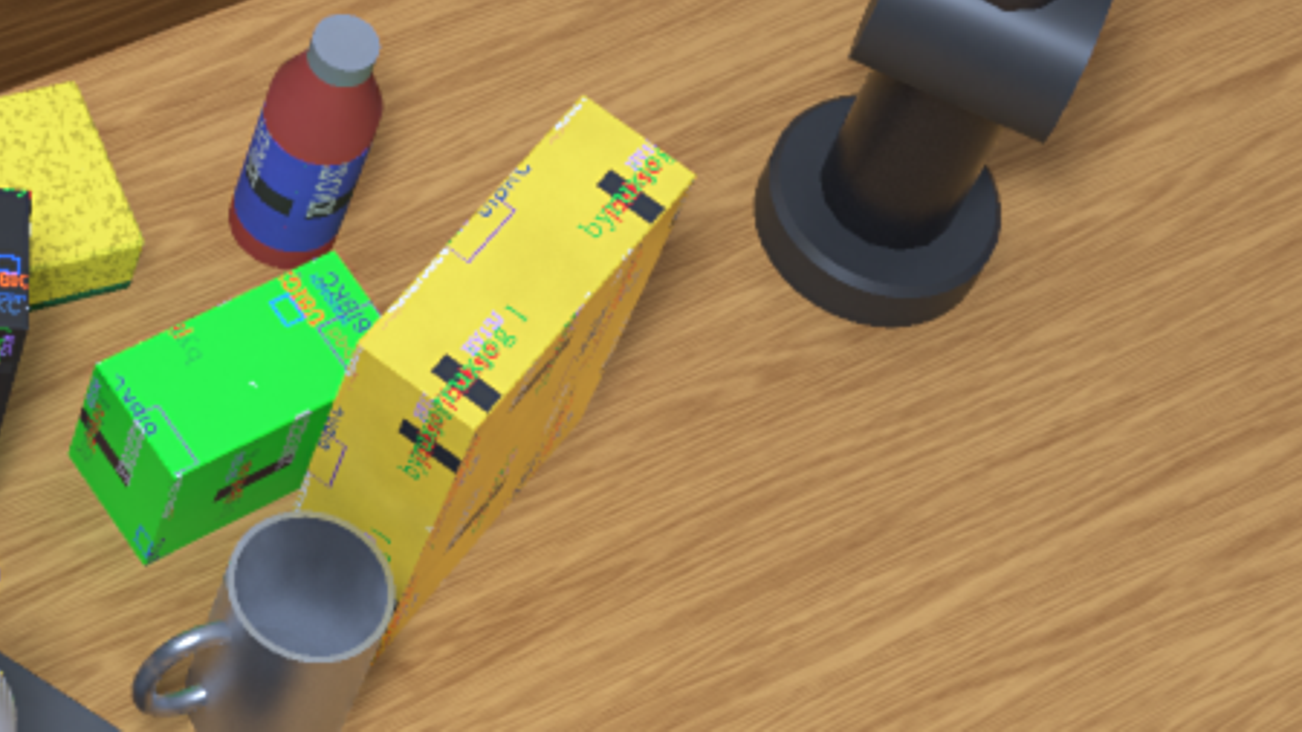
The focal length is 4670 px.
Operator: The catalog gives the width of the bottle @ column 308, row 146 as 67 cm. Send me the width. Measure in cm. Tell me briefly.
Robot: It looks closer to 5 cm, so I'd double-check that 67 cm.
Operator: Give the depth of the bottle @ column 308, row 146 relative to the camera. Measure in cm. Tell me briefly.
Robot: It's roughly 206 cm from the lens.
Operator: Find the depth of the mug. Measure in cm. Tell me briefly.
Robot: It's 201 cm away.
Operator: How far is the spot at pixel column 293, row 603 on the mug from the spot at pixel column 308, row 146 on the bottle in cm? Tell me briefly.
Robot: 20 cm or so.
